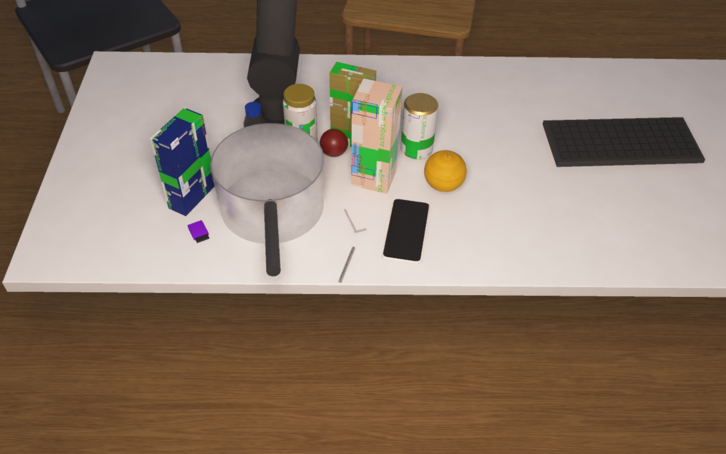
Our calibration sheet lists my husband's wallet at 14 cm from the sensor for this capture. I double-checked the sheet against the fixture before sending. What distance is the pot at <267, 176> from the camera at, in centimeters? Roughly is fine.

143

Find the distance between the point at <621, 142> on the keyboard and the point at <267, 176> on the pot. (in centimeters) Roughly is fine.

72

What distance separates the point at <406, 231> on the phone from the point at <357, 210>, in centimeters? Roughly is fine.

11

